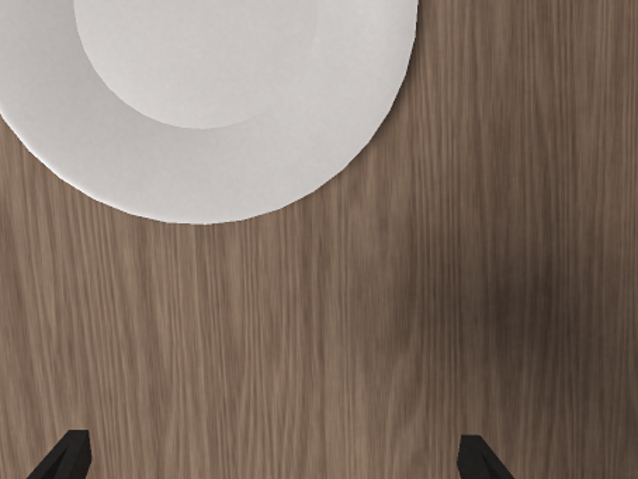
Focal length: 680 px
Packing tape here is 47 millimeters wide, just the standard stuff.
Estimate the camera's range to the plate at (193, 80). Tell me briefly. It's about 247 millimeters away.
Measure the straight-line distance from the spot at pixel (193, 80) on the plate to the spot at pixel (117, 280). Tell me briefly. Somewhere around 80 millimeters.
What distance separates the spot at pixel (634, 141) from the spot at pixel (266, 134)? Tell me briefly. Looks like 144 millimeters.
